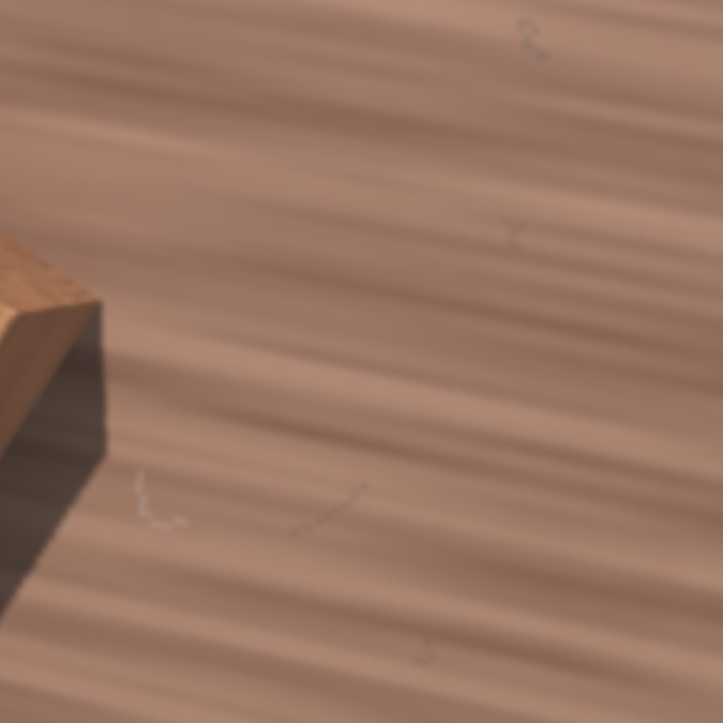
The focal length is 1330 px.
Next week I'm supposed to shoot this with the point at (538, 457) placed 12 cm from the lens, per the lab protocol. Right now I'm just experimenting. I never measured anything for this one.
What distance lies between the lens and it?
Approximately 13 cm.
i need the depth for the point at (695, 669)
Approximately 13 cm.
